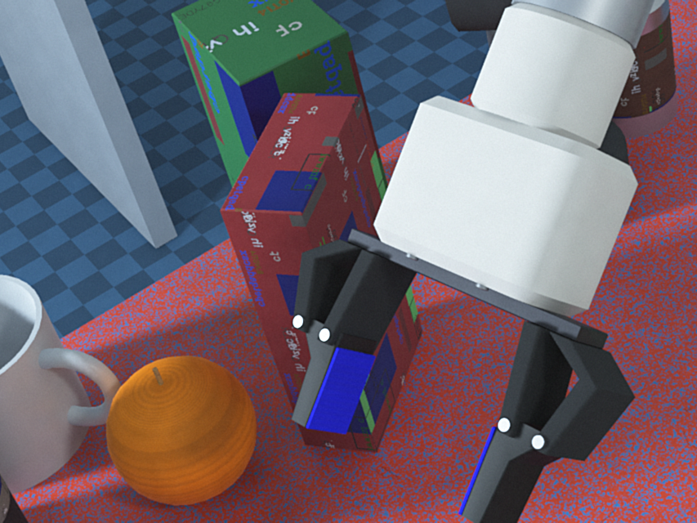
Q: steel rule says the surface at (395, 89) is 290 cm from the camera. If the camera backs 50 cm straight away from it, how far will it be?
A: 340 cm
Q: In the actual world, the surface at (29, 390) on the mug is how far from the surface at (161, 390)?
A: 10 cm
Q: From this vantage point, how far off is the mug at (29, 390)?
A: 87 cm
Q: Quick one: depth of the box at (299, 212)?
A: 74 cm
